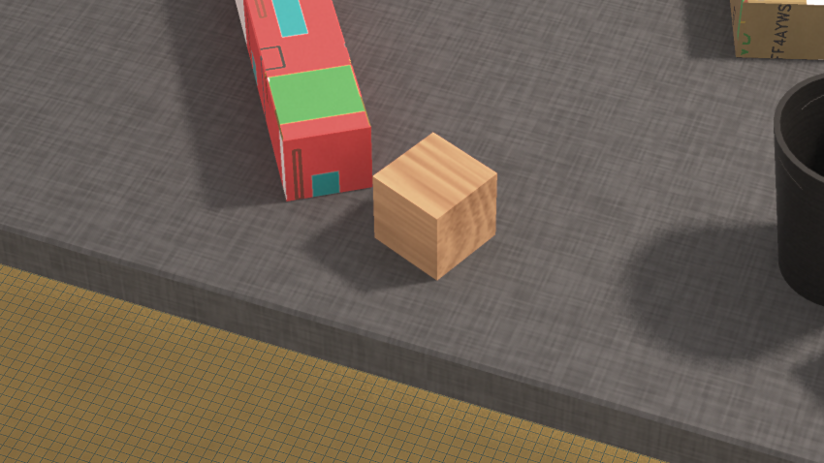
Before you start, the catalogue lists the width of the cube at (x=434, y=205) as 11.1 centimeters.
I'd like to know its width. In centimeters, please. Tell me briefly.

11.1 centimeters wide.

